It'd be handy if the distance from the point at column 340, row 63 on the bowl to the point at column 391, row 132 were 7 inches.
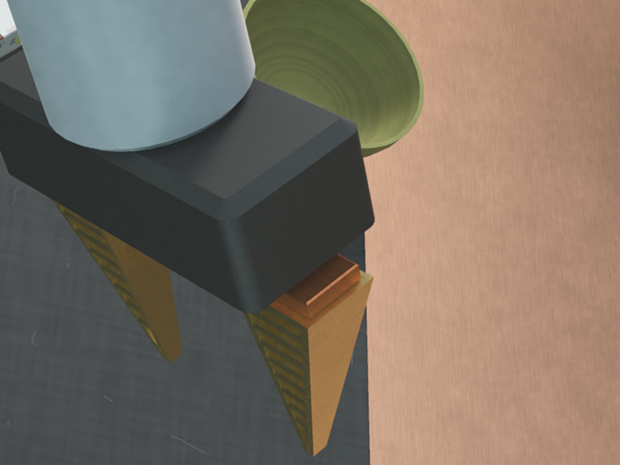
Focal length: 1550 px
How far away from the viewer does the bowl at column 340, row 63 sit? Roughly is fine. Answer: 39 inches
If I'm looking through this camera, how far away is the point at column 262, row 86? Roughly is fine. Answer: 18 inches
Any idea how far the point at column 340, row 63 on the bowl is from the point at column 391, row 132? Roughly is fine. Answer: 3 inches
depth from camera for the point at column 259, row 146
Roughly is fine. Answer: 17 inches
